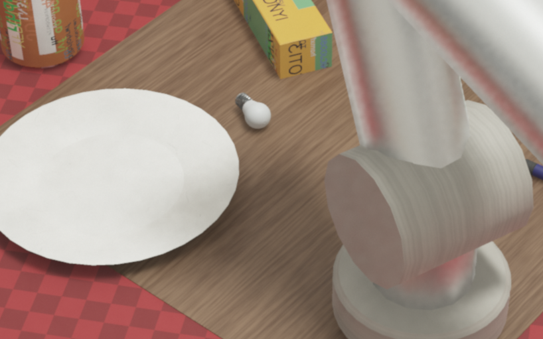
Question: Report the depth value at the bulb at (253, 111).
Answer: 122.3 cm

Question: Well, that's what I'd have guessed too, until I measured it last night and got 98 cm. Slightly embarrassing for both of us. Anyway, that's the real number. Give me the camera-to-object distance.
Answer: 98 cm

